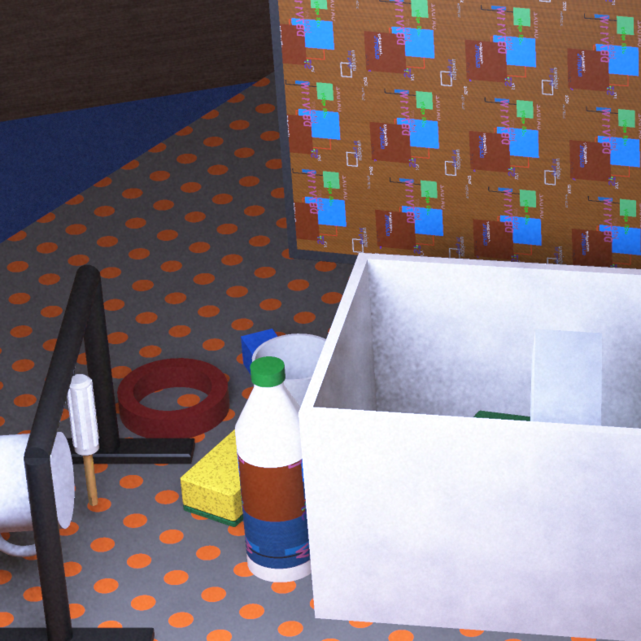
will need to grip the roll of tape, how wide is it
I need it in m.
0.11
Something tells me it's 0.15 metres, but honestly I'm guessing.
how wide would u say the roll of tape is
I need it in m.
0.11
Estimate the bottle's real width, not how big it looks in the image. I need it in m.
0.06
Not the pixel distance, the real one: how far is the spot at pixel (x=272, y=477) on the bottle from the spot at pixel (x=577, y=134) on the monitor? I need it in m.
0.43
